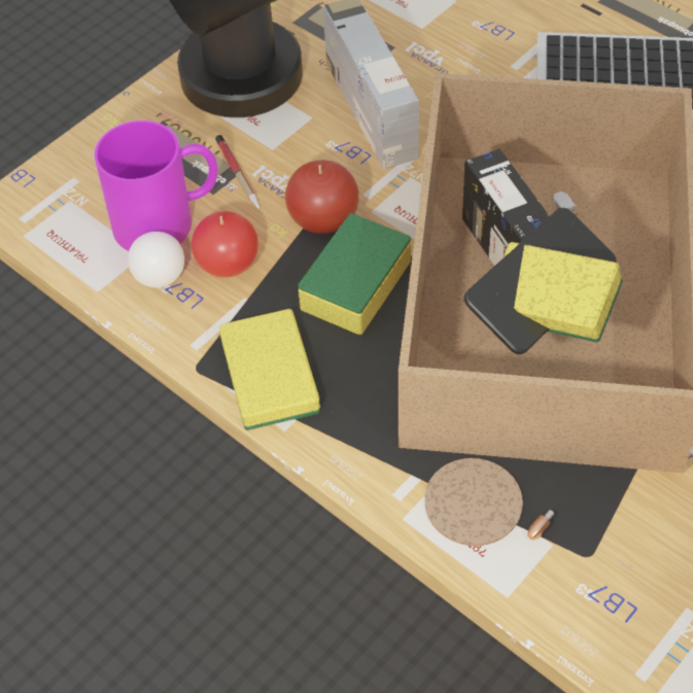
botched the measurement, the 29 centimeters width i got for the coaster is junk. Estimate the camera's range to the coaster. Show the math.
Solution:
True size ≈ 8.7 cm
Endpoints: (424, 501), (521, 501)
Size in the image = 521 - 424 = 97 px
Focal length ≈ 1420 px
Distance from the camera = focal length × true size / size in the image = 1420 × 8.7 / 97 = 127.4 cm
